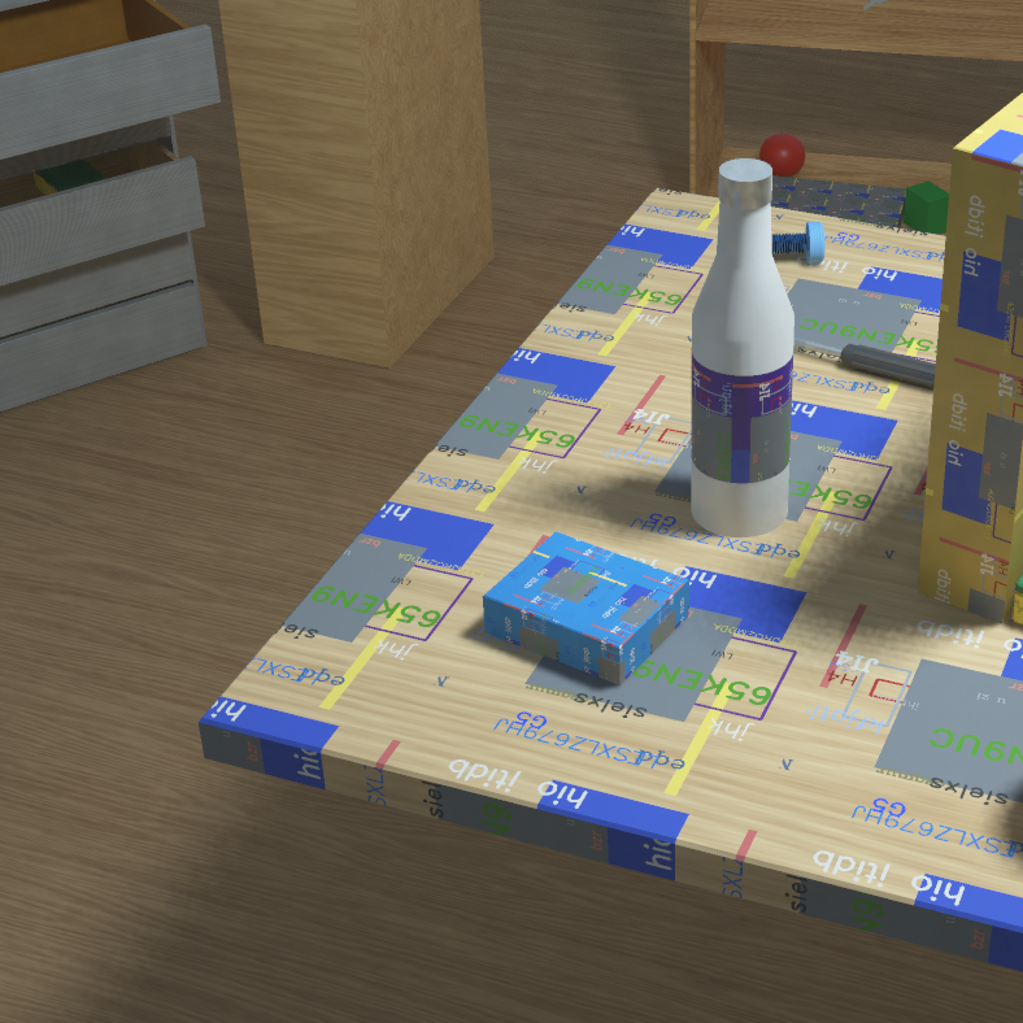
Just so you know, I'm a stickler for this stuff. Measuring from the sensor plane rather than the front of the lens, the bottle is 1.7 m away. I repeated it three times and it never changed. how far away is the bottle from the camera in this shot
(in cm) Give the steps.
Depth ≈ 170.0 cm (given)
So the depth is 170.0 cm.
